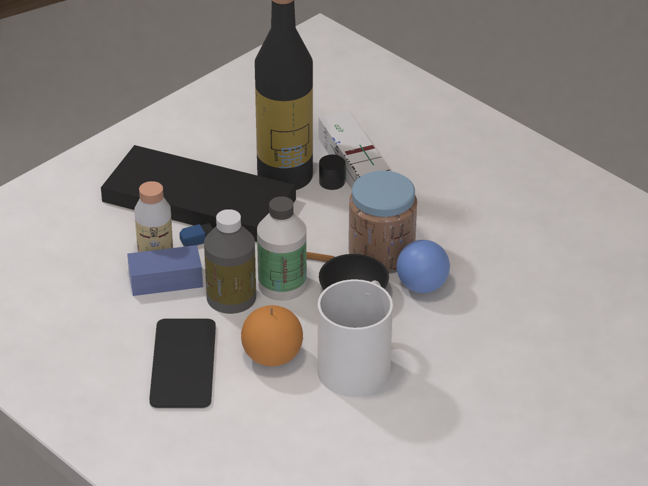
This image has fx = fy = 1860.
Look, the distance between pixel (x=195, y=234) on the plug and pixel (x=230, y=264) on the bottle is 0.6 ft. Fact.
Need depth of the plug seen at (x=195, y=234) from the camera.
About 9.2 ft
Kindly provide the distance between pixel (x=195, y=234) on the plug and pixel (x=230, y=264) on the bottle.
0.6 ft
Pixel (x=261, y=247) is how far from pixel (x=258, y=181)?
About 0.8 ft
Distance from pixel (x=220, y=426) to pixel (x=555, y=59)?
About 7.6 ft
